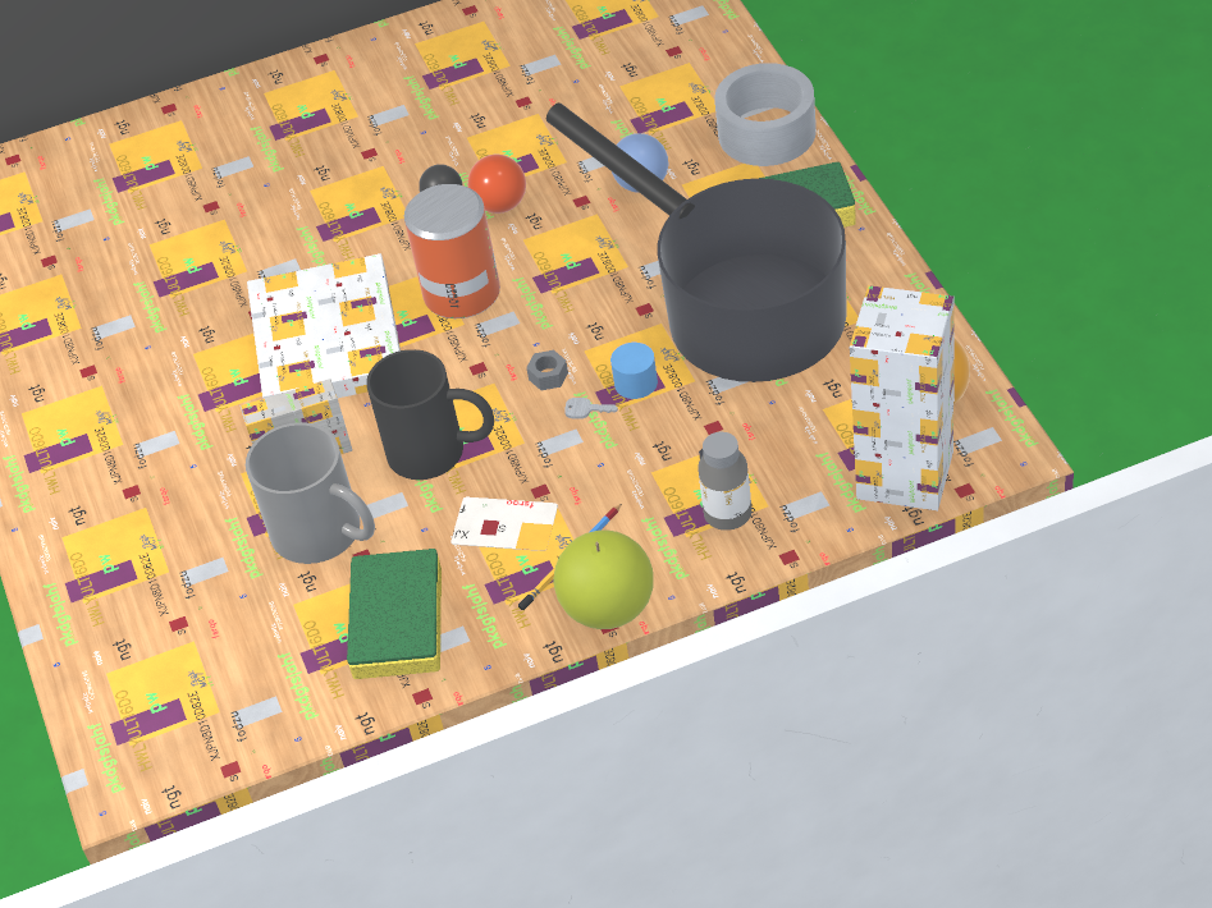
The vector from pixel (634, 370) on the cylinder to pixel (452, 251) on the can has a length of 0.2 m.
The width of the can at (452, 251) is 0.07 m.
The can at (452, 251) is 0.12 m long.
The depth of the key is 2.1 m.
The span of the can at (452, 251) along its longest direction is 0.12 m.
